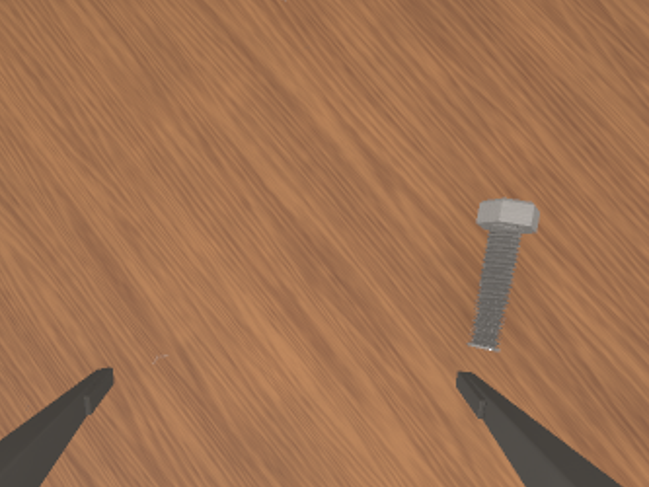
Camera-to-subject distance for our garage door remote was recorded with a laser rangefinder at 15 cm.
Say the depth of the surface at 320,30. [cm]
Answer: 27.5
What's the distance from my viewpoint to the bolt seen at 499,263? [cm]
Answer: 23.5
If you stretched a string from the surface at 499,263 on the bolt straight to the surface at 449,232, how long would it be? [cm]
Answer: 3.3
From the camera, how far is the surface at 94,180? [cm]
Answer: 27.2
